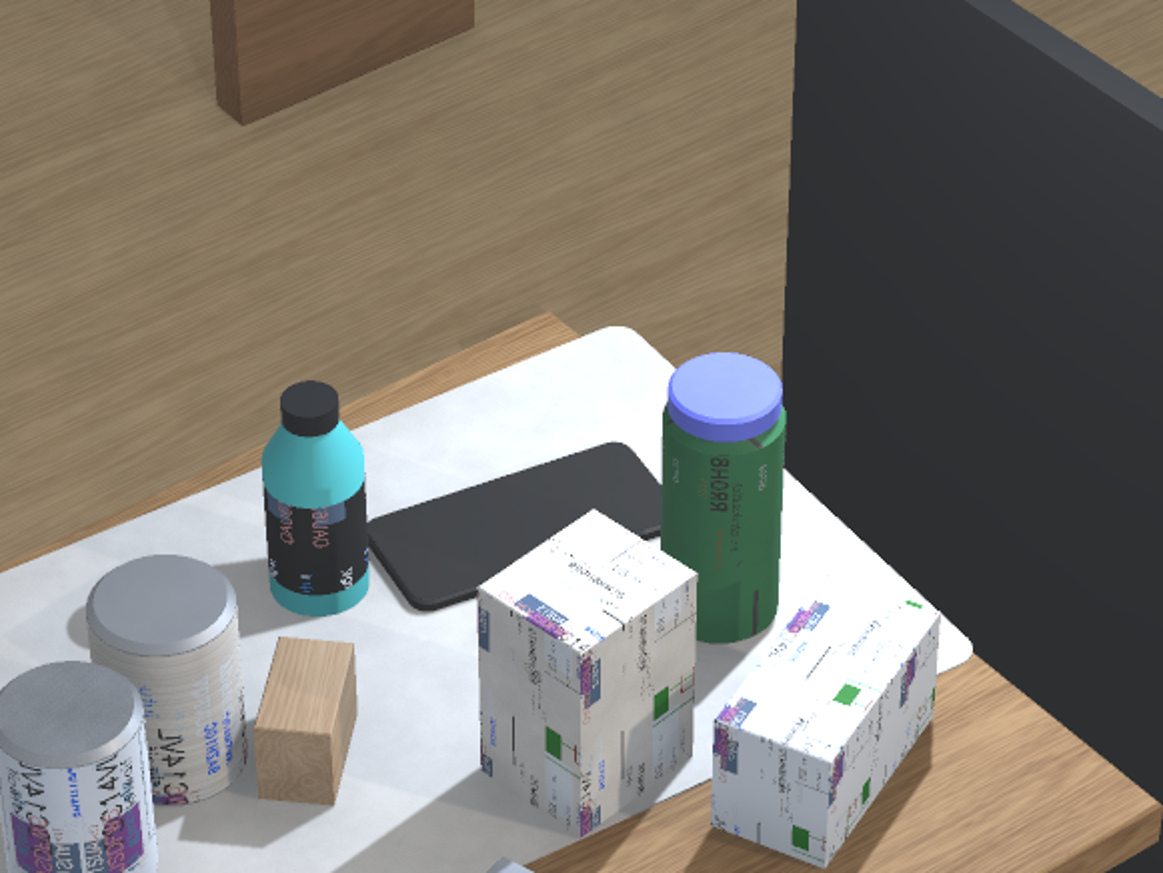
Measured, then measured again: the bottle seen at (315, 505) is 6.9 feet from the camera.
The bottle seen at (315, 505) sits 6.9 feet from the camera.
